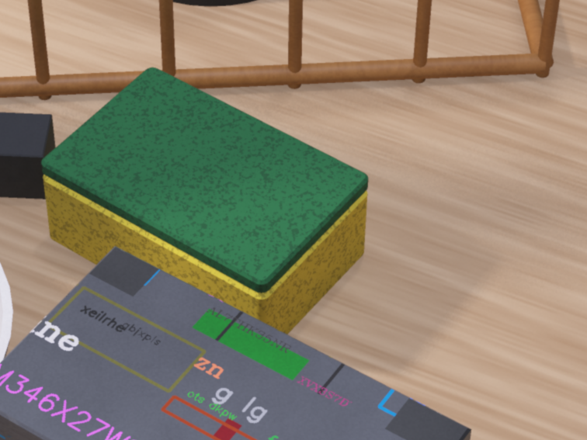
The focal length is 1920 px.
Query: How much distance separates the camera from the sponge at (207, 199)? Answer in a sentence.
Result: Measured from the camera, the sponge at (207, 199) is 61.9 centimetres away.
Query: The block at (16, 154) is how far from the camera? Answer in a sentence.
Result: Relative to the camera, the block at (16, 154) sits at a depth of 65.6 centimetres.
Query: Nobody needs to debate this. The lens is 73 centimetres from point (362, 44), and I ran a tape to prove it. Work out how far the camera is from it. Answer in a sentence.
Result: The range from the camera to point (362, 44) is 73 centimetres.
